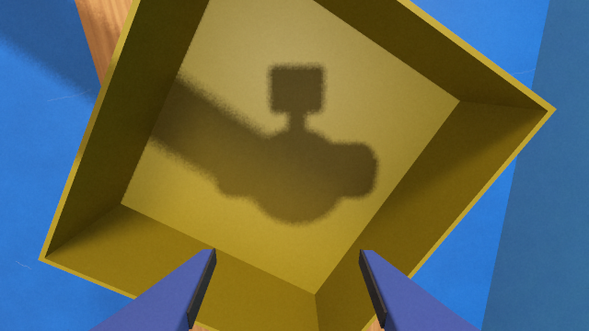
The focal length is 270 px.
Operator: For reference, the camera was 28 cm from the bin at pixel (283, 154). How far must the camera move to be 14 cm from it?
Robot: Going by the figure you gave, it's 14 cm.
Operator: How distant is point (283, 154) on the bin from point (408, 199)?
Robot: Straight line: 13.2 cm.
